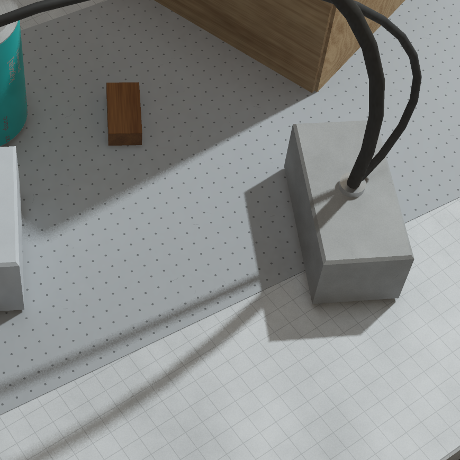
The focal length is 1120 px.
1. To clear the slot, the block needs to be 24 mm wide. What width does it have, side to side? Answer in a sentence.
The true width of the block is 25 mm.
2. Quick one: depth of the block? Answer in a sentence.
Measured from the camera, the block is 830 mm away.
